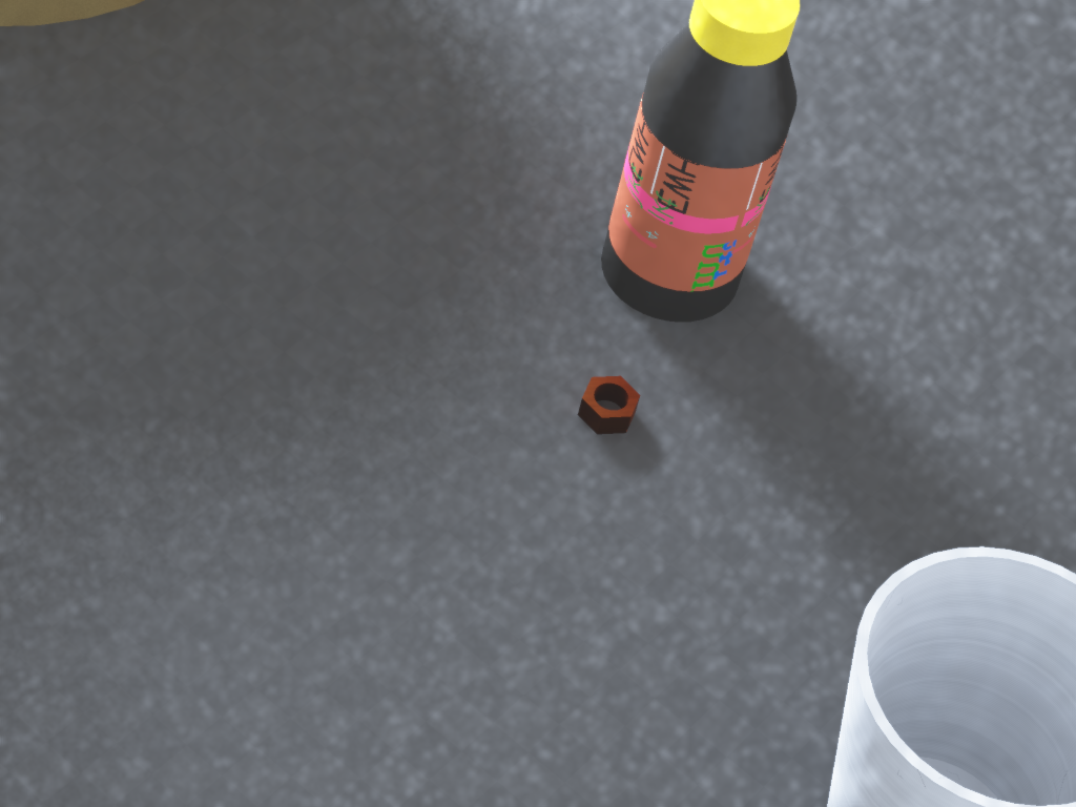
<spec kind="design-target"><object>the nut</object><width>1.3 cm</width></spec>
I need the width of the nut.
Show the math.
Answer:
Depth ≈ 82.8 cm
Opposite edges: (583, 394), (632, 415)
Apparent size = √((632 − 583)² + (415 − 394)²) = 53 px
Focal length ≈ 2720 px
Actual size = depth × apparent size ÷ focal length = 82.8 × 53 ÷ 2720 = 1.6 cm
